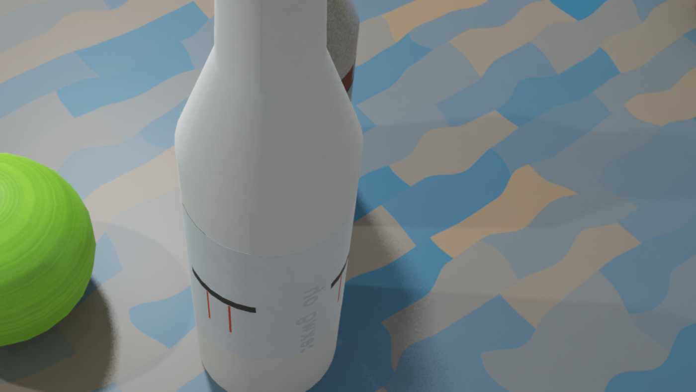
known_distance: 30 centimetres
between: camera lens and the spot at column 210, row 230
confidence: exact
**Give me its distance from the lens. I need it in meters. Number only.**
0.3

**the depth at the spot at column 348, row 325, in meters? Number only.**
0.417

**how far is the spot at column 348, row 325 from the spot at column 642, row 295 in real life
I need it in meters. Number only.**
0.136

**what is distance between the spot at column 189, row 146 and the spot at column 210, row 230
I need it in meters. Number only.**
0.03

